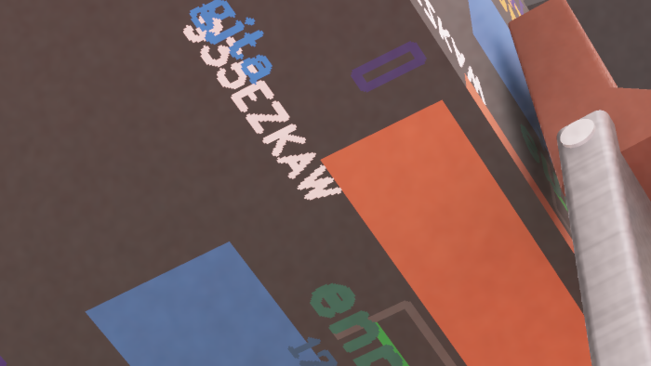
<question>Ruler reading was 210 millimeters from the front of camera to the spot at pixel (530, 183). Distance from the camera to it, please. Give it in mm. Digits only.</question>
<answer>210</answer>
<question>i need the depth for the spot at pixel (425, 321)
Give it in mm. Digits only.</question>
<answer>218</answer>
